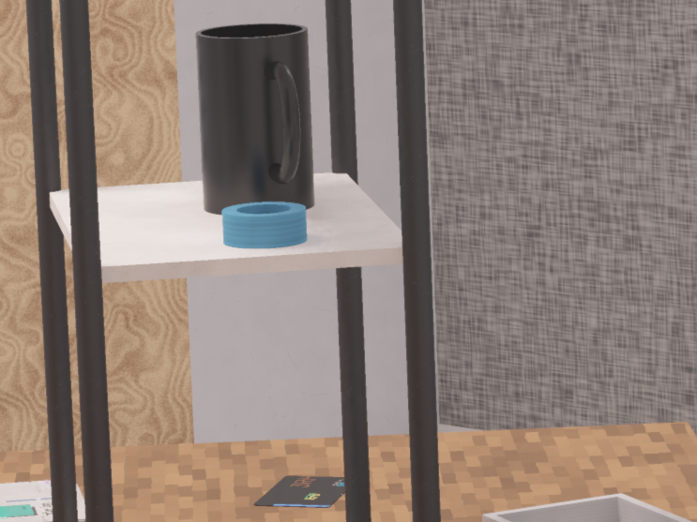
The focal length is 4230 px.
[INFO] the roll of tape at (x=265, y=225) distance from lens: 2.43 m.
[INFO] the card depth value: 2.93 m.
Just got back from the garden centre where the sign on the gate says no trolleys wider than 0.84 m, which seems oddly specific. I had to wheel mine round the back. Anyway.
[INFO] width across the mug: 0.07 m.
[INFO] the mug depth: 2.53 m.
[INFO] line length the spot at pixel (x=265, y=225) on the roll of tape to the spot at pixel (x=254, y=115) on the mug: 0.12 m.
